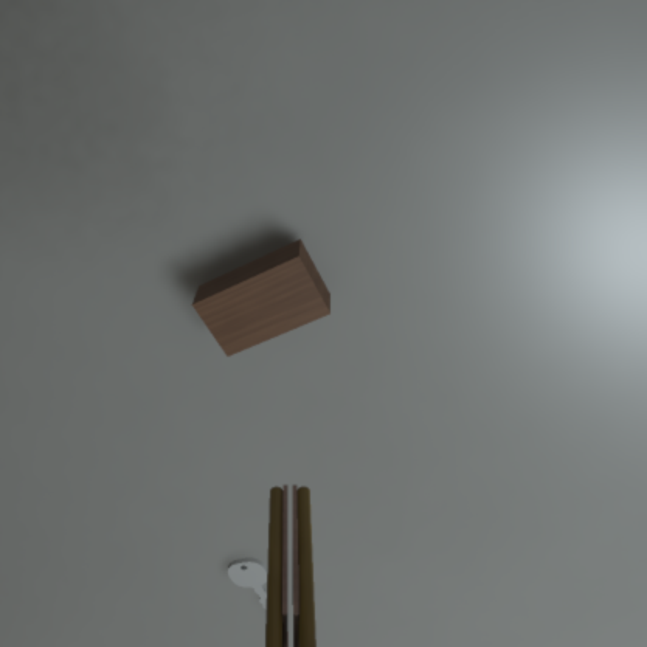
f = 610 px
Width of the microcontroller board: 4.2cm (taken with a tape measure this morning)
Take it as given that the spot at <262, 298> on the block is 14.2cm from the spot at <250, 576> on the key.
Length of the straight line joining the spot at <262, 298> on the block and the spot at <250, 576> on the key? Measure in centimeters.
14.2cm
